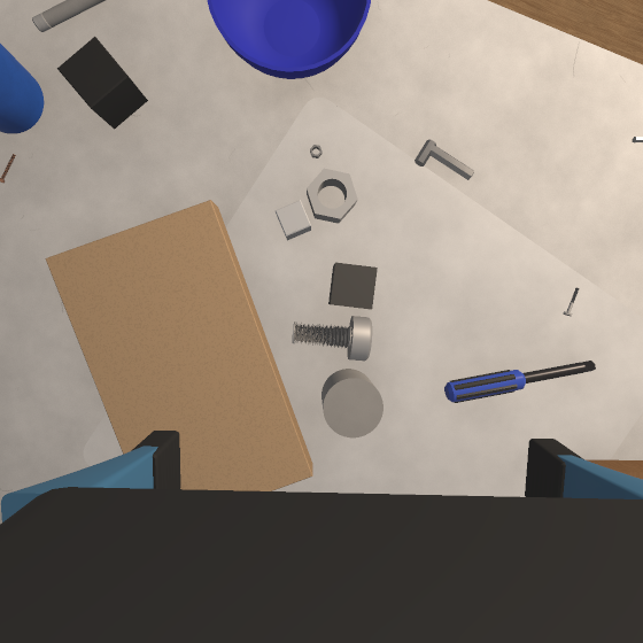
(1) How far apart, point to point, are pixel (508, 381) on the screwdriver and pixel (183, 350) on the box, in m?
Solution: 0.283 m
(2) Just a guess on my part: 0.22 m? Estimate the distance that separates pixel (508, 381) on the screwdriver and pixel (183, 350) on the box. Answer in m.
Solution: 0.283 m
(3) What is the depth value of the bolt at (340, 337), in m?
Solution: 0.33 m
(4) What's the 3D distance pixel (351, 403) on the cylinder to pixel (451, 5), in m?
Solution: 0.359 m
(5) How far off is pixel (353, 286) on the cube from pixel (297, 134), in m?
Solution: 0.147 m
